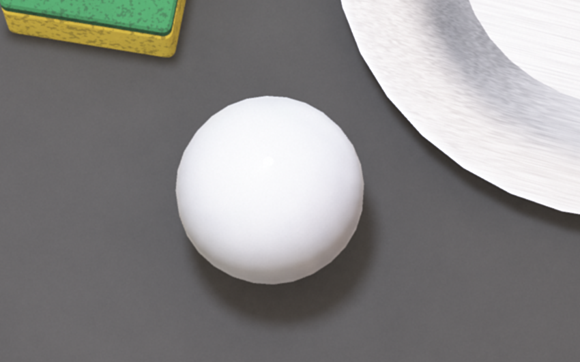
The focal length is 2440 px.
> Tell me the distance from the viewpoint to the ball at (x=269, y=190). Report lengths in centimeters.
83.2 centimetres
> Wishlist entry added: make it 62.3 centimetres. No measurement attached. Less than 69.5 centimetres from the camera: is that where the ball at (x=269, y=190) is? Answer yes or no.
no
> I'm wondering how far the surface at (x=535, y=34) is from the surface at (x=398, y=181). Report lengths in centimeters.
7.7 centimetres
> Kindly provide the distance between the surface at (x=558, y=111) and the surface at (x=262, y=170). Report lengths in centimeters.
13 centimetres
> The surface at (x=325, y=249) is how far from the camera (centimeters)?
84.7 centimetres
